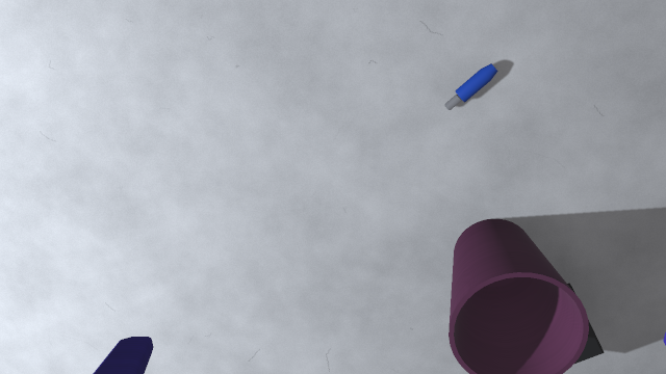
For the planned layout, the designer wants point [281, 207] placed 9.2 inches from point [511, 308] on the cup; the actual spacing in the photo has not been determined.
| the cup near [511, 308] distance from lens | 17.8 inches. |
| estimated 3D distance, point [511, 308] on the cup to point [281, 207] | 6.8 inches. |
